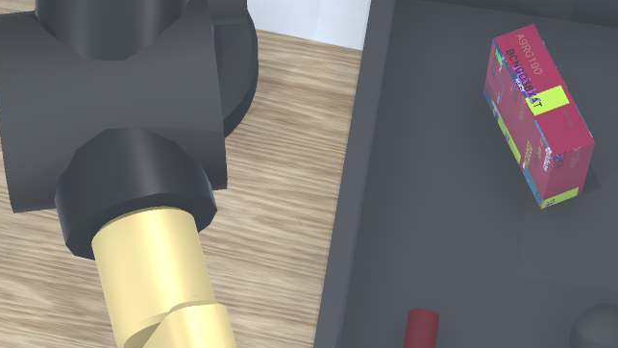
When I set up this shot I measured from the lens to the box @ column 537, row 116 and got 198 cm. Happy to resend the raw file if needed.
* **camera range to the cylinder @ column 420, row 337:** 198 cm
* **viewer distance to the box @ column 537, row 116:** 198 cm
